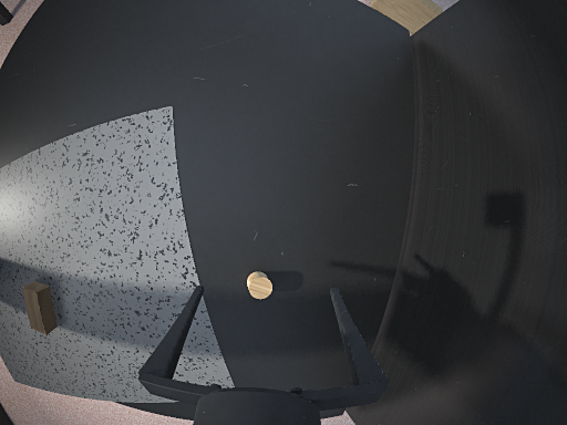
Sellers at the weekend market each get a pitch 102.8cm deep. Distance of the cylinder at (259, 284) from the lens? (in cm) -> Looks like 22.9cm.
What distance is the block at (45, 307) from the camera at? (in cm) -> Around 16.1cm.
